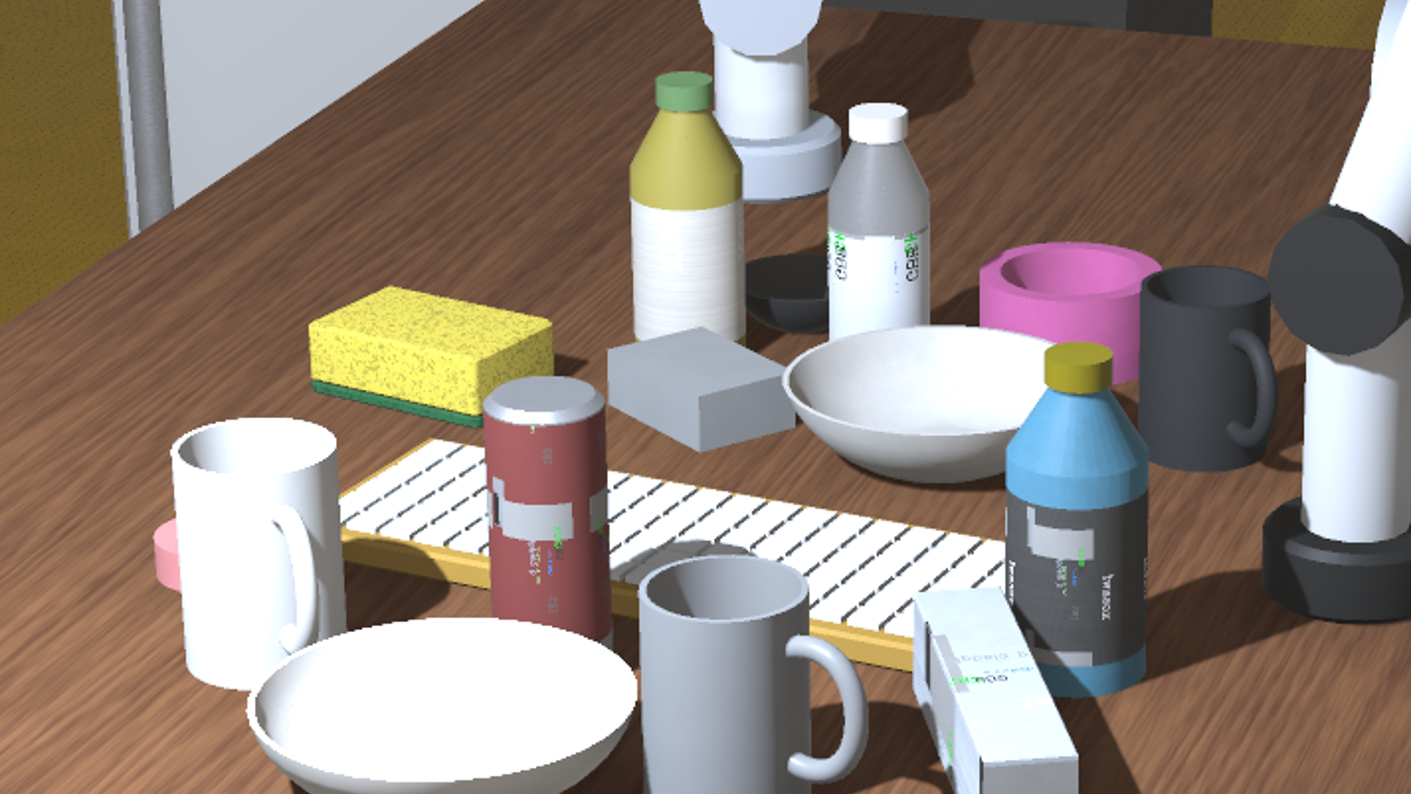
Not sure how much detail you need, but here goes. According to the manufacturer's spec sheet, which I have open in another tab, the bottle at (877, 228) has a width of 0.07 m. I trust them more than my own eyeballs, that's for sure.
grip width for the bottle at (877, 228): 0.07 m
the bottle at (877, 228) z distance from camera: 2.92 m
